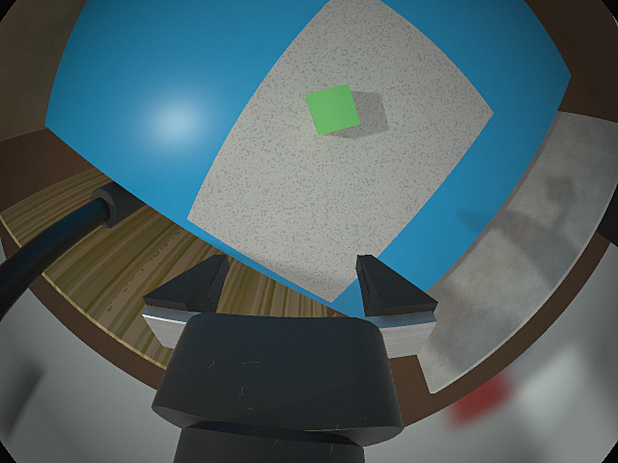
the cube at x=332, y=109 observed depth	24.9 cm.
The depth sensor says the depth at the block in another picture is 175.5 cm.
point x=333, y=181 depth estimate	34.2 cm.
